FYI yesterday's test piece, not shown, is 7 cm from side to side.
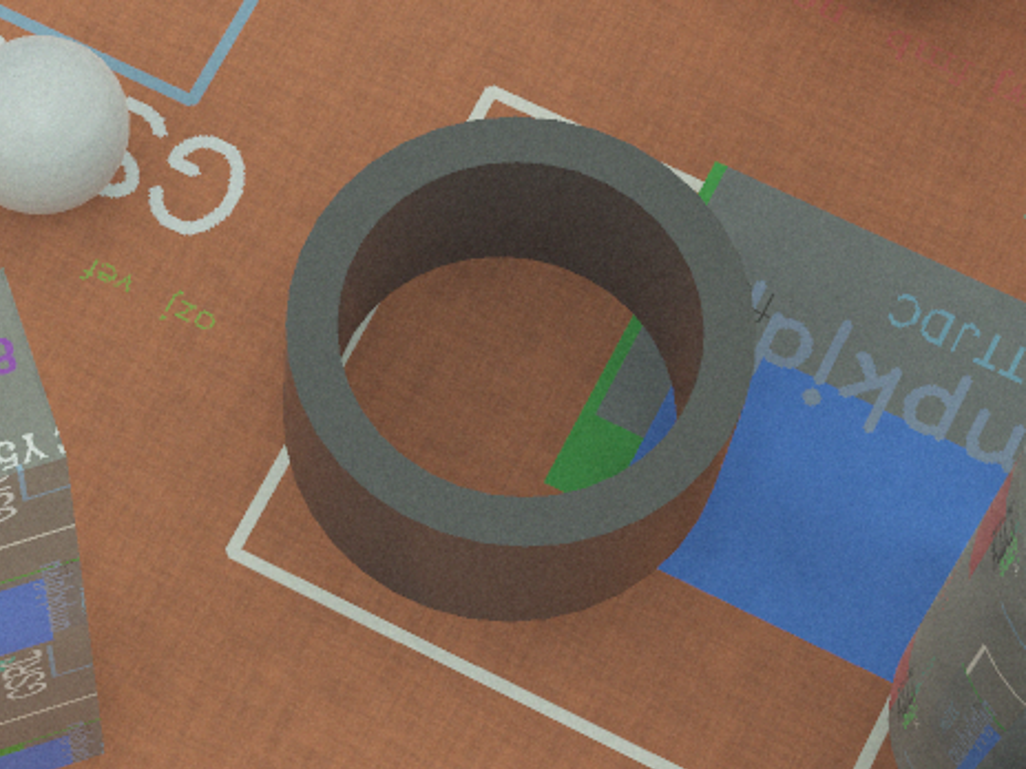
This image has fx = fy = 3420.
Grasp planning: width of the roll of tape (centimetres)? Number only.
9.5
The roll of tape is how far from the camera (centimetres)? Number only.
74.7
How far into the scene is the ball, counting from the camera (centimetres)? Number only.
74.3
